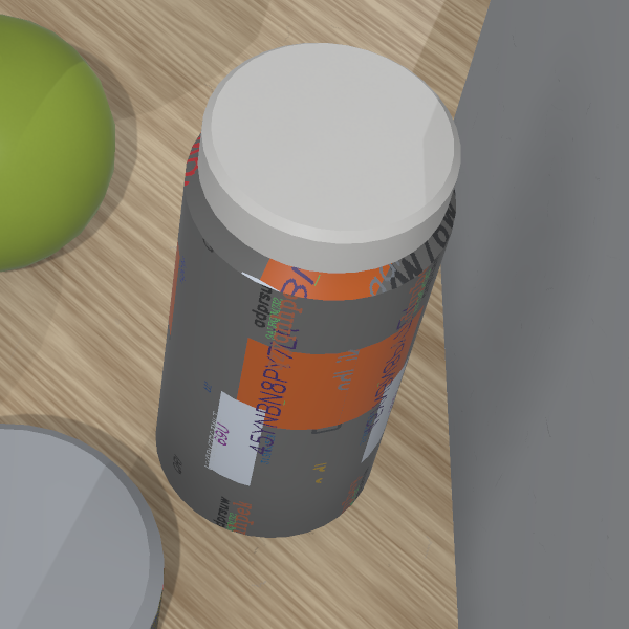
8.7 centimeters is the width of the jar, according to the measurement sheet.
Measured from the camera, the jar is 52.5 centimeters away.
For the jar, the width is 8.7 centimeters.
